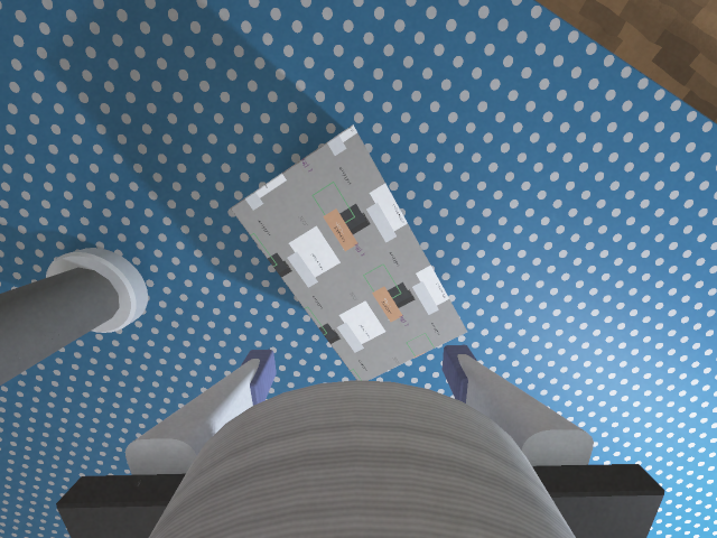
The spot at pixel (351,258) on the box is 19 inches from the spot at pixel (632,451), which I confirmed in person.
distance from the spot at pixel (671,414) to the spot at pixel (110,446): 29.2 inches.
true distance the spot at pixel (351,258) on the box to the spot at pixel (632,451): 19 inches.
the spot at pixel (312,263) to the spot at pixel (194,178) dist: 6.4 inches.
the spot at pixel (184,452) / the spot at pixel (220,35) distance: 12.1 inches.
